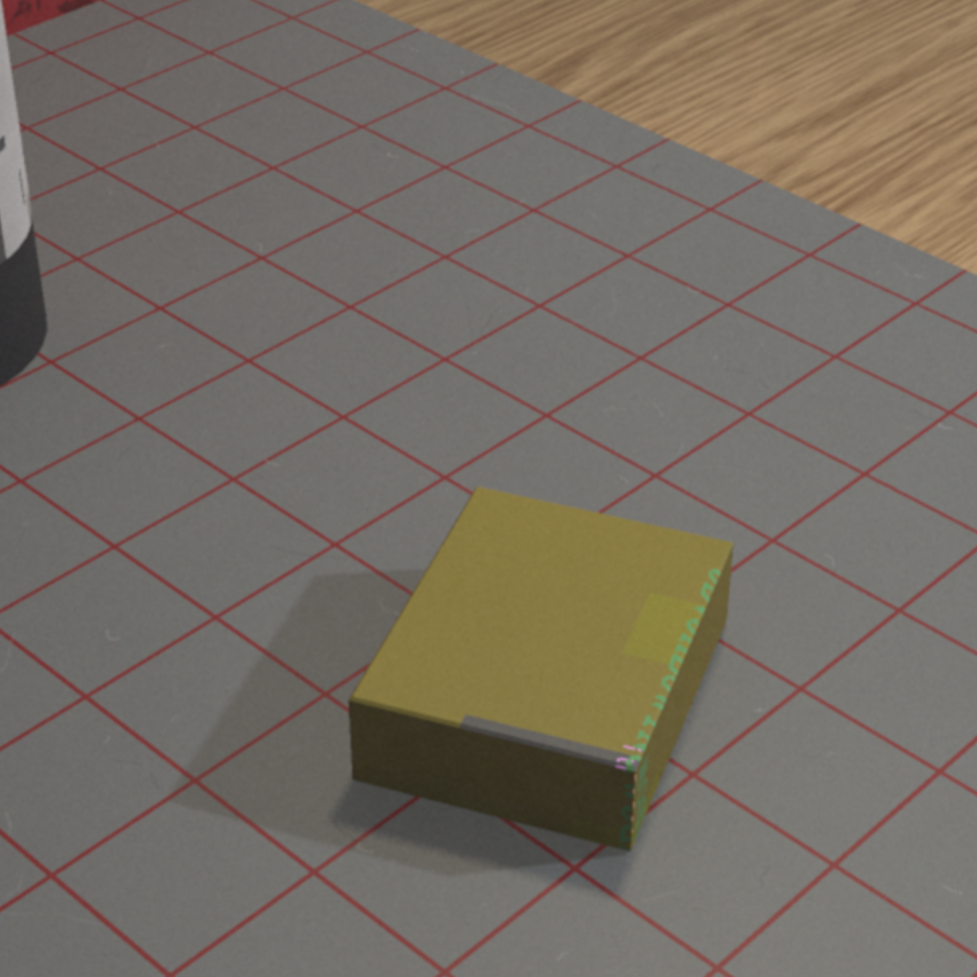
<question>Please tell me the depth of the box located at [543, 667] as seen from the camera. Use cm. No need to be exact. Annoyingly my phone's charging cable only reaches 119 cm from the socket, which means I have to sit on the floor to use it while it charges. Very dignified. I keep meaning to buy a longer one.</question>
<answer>53</answer>
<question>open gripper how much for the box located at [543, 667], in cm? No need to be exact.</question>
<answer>8</answer>
